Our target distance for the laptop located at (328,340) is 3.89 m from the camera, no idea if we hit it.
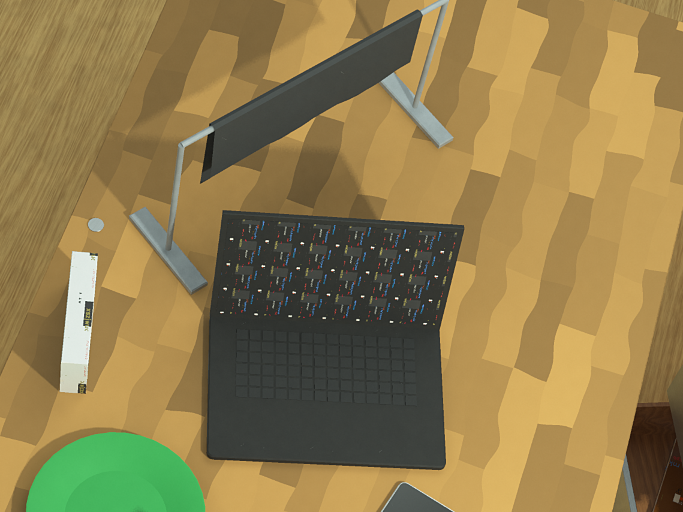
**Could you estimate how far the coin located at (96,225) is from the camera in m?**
It's 2.97 m away.

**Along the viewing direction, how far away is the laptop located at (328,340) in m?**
Close to 2.91 m.

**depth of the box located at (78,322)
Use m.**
Approximately 2.78 m.

